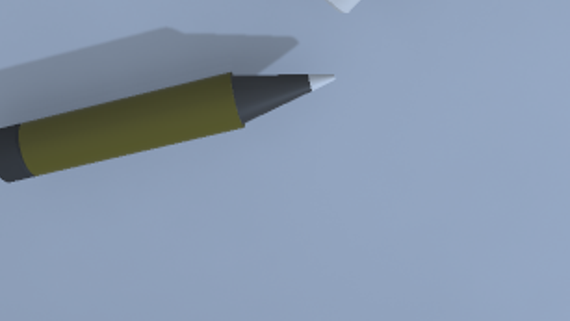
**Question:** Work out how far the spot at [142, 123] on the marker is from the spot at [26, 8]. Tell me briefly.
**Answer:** Close to 0.039 metres.

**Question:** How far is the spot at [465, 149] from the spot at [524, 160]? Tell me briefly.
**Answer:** About 0.016 metres.

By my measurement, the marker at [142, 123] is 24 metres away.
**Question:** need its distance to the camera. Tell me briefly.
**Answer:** That 24 metres doesn't fit this picture. I'd estimate 0.199 metres.

